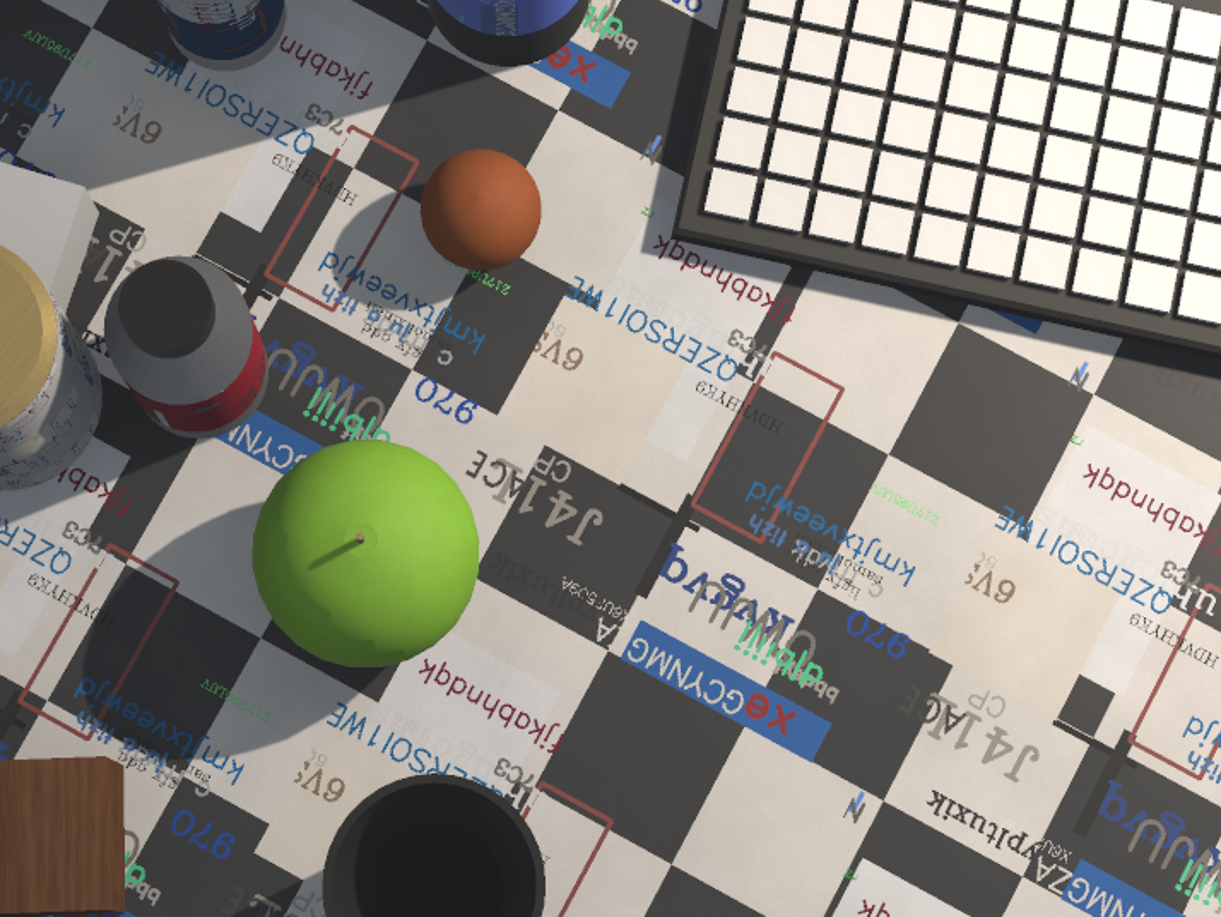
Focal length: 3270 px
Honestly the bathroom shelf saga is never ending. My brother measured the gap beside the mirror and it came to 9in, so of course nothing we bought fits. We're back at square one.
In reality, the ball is 1.6in wide.
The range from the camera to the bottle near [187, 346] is 41.1in.
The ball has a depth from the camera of 44.5in.
